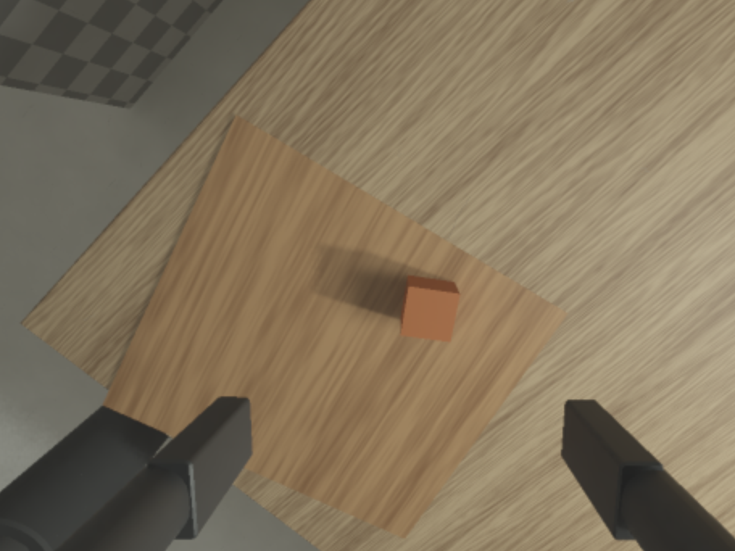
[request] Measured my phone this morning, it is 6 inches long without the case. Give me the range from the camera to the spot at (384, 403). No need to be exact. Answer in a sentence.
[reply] The spot at (384, 403) sits 15 inches from the camera.
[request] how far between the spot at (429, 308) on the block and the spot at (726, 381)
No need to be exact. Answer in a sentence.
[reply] A straight line from the spot at (429, 308) on the block to the spot at (726, 381) would be 11 inches long.
